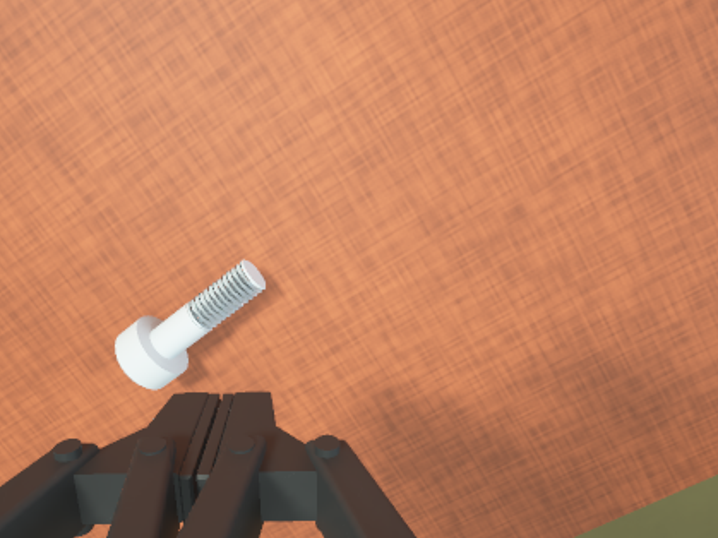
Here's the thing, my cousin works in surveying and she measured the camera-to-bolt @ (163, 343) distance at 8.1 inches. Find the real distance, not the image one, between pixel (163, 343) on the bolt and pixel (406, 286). It comes to 4.4 inches.
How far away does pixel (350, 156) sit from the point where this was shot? The depth is 8.4 inches.
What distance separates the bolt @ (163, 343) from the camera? That's 8.1 inches.
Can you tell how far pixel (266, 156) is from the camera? 8.3 inches.
